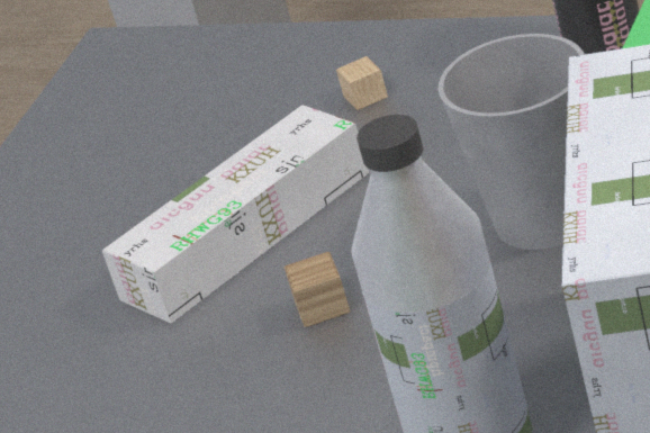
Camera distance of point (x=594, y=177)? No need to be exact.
48 inches.

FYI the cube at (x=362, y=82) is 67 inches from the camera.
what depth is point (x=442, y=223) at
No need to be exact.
50 inches.

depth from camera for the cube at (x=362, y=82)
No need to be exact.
67 inches.

